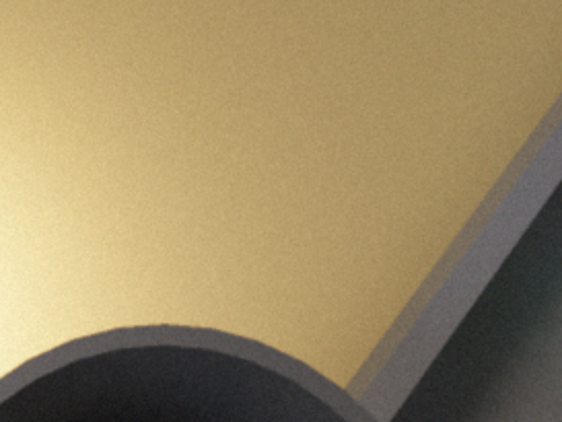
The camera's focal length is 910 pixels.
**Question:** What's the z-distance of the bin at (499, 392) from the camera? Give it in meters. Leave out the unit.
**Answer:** 0.243

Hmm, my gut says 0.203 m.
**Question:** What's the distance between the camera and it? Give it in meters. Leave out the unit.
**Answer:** 0.243

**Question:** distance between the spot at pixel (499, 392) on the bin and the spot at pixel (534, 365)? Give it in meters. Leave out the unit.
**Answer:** 0.012

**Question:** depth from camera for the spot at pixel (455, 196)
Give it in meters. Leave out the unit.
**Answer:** 0.263

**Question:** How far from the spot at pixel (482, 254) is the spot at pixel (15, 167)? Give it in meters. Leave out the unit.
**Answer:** 0.128

